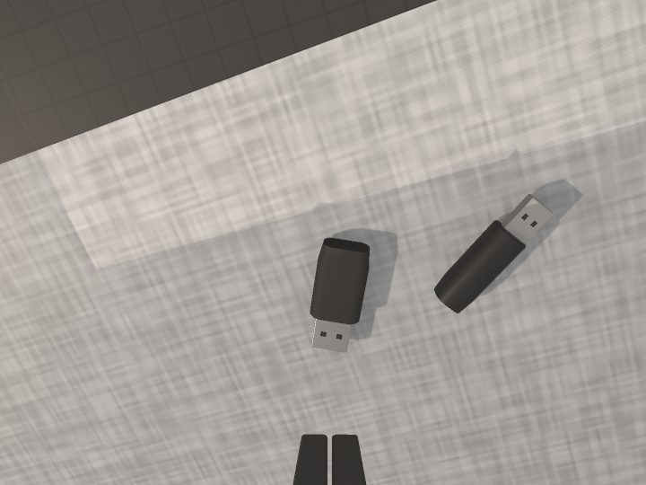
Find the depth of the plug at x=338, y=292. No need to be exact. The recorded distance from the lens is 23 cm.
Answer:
That's 23 cm.
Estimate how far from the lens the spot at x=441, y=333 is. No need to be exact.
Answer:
25 cm from the camera.
